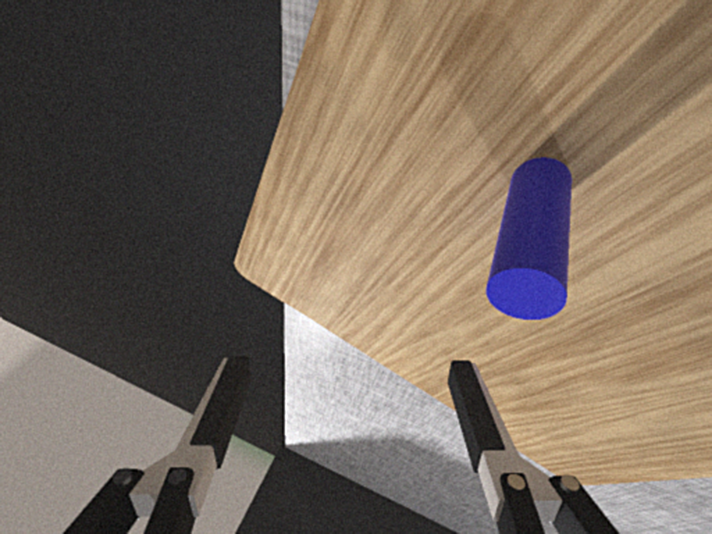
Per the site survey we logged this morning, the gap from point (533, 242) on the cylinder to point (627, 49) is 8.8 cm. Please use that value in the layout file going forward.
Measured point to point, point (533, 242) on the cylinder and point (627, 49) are 8.8 cm apart.
